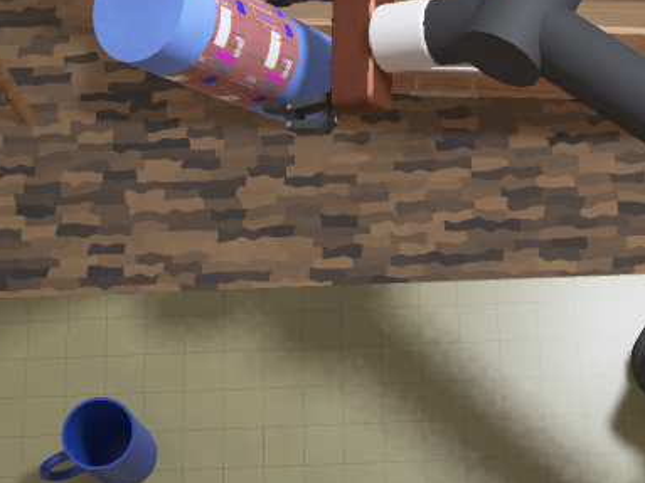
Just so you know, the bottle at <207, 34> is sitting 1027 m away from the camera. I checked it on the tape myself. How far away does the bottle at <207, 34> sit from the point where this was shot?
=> I think there's been a mix-up: it looks like 1027 mm, not 1027 m.
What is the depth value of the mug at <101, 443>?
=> Its depth is about 1323 mm.
